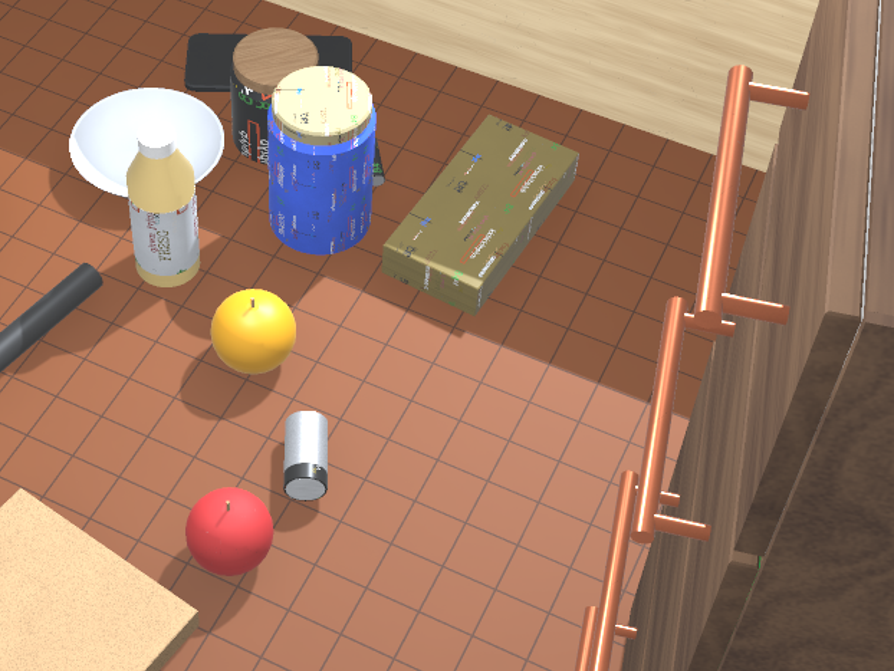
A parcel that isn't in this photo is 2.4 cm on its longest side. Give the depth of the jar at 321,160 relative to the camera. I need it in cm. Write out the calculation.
Physical size ~ 16.0 cm
Endpoints: (321, 66), (321, 253)
Size in the image = 253 - 66 = 187 px
Focal length ~ 1660 px
Distance = focal length * physical size / size in the image = 1660 * 16.0 / 187 = 142.0 cm
